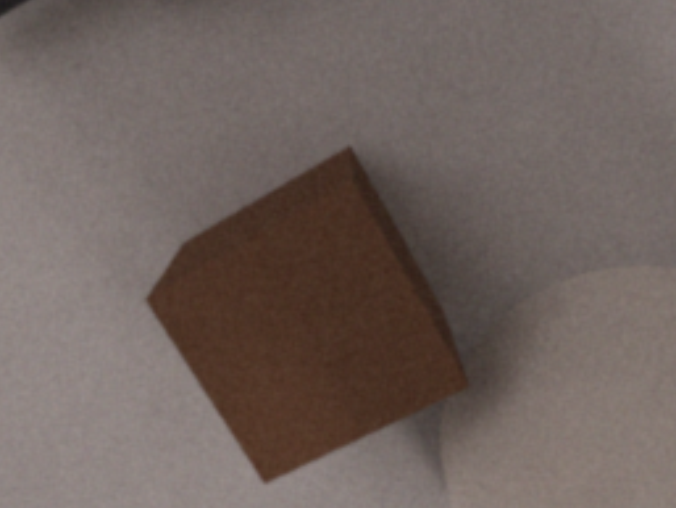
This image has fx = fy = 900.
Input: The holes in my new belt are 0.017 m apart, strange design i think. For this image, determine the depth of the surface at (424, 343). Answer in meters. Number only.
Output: 0.16
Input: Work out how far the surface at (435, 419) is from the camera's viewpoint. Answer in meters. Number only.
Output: 0.209
